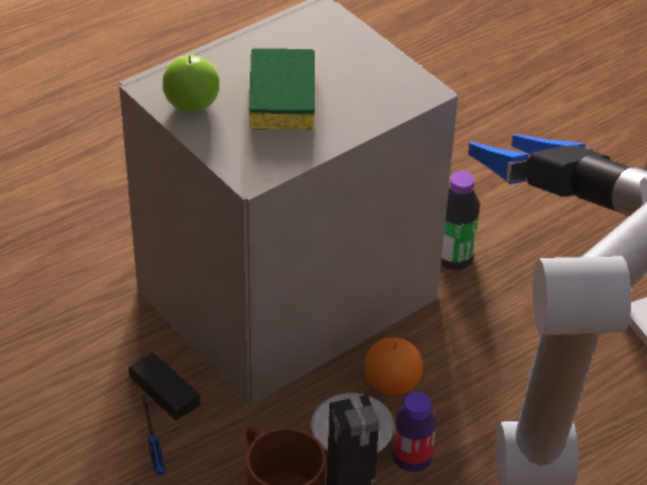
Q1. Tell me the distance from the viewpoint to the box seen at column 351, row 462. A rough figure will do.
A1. 1.7 metres.

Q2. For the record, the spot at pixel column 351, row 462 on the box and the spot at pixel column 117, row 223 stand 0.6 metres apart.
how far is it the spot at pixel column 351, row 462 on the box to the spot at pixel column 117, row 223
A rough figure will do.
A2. 0.6 metres.

